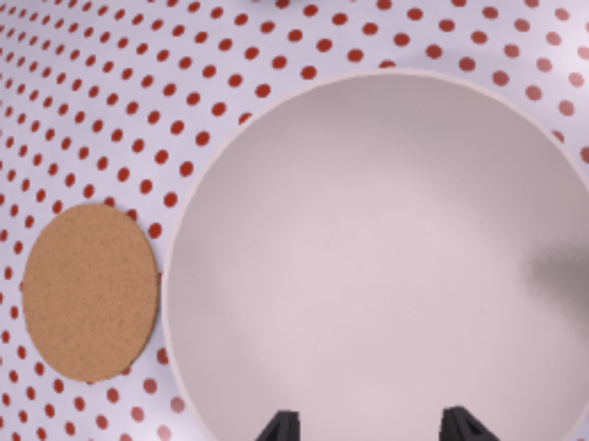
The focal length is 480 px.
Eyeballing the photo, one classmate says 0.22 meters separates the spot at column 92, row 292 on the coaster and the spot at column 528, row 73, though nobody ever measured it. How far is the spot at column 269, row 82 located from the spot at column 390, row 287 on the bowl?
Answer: 0.125 meters.
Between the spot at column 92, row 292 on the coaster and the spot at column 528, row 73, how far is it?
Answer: 0.26 meters.
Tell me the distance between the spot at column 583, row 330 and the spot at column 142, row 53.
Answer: 0.281 meters.
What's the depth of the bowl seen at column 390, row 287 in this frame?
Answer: 0.21 meters.
